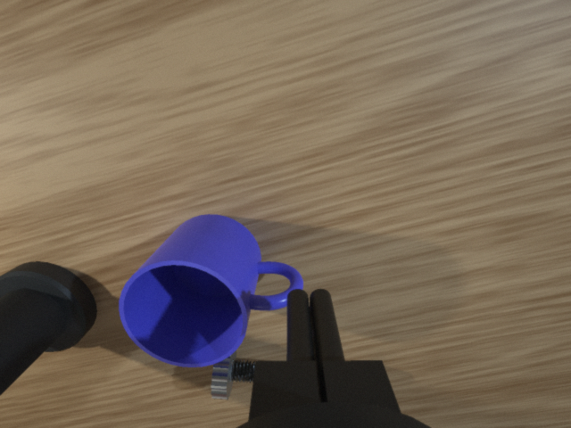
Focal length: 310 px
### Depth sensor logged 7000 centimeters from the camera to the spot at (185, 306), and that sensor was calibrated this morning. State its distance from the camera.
About 26.2 centimeters, going by the photo. Is 7000 centimeters a typo?

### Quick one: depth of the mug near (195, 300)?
27.5 centimeters

